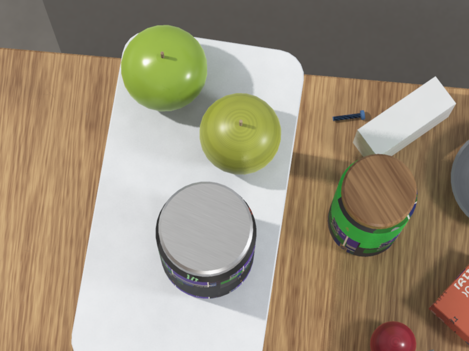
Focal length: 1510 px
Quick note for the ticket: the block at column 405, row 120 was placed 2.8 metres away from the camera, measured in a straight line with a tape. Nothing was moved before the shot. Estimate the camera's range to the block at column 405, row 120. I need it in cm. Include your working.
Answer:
Distance from the camera = 280.0 cm (your figure)
Answer: 280.0 cm
